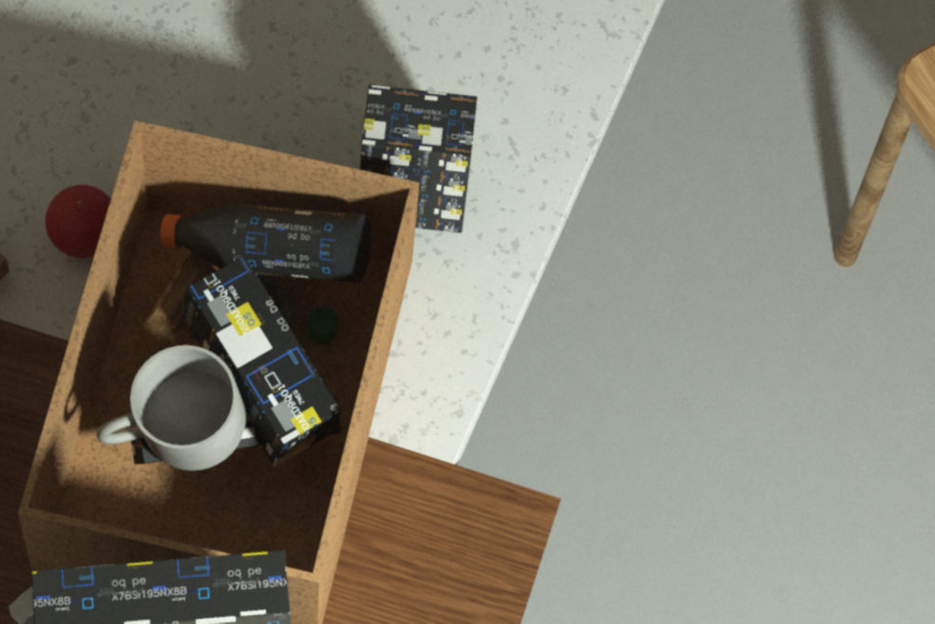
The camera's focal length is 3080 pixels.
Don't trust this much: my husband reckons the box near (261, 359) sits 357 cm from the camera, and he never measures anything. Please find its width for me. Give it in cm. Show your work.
Depth ≈ 266.2 cm
Edges: (233, 376), (295, 338)
Size in pixels = sqrt((295 - 233)^2 + (376 - 338)^2) = 73 px
Physical size = depth * size in pixels / focal length = 266.2 * 73 / 3080 = 6.3 cm
